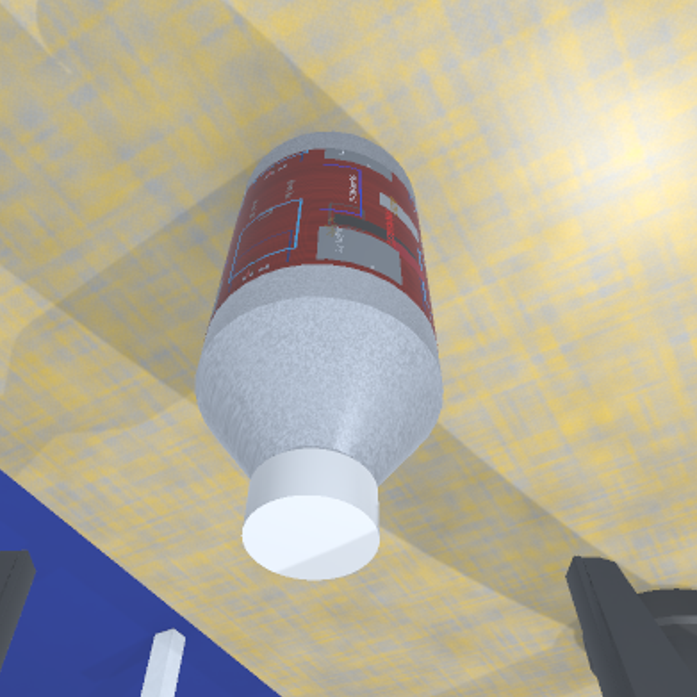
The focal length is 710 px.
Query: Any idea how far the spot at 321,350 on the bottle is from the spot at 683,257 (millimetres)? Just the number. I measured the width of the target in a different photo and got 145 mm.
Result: 183
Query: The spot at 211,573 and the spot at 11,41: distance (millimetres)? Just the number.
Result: 301
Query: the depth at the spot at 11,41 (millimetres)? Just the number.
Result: 231
